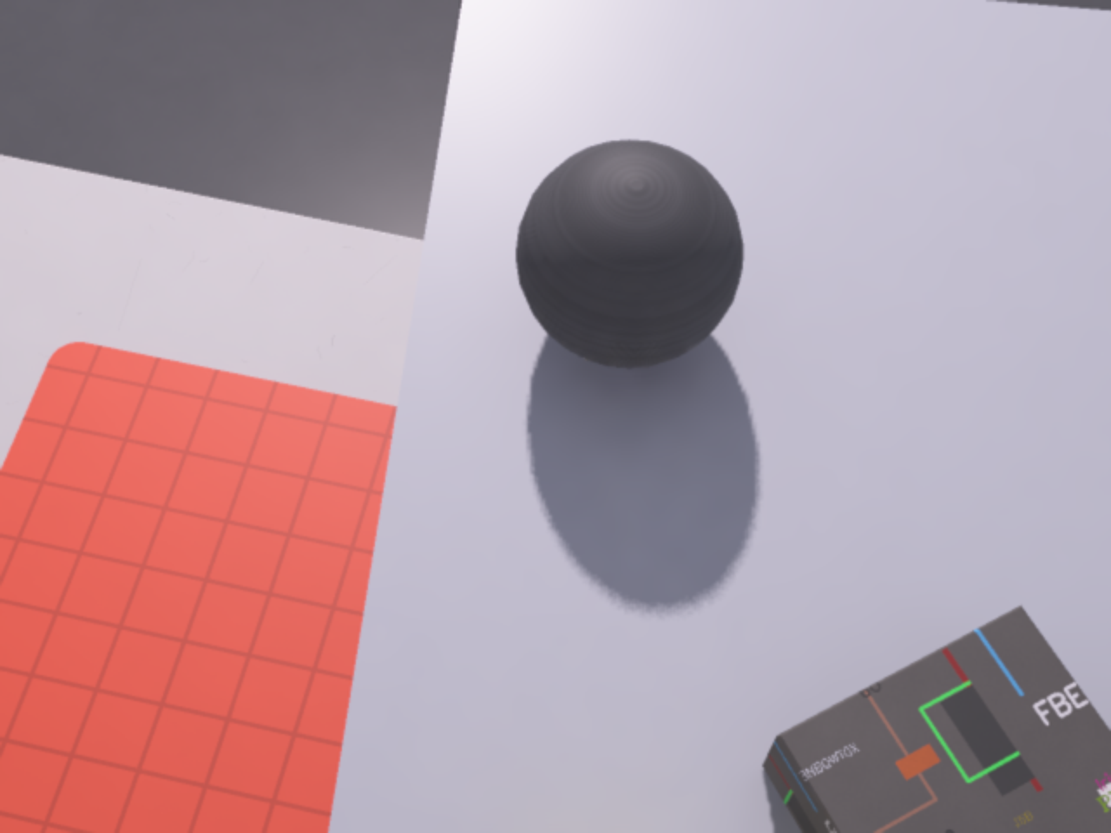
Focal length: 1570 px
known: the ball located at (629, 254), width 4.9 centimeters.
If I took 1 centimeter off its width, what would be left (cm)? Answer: 3.9 centimeters.
